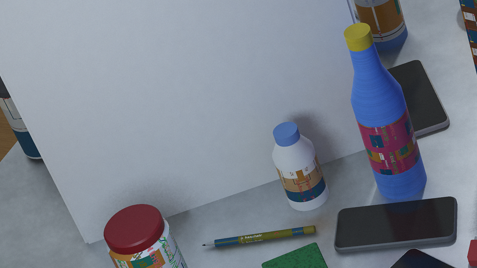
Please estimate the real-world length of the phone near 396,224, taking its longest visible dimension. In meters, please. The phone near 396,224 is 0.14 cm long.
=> That 0.14 cm doesn't fit this picture. I'd estimate 0.14 m.
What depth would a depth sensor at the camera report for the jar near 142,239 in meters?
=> 1.5 m
